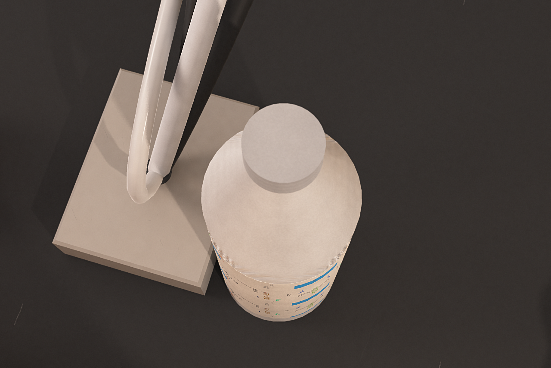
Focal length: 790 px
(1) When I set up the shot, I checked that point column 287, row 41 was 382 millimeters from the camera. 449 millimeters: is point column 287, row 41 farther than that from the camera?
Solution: no
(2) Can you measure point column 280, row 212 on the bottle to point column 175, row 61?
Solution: around 182 millimeters
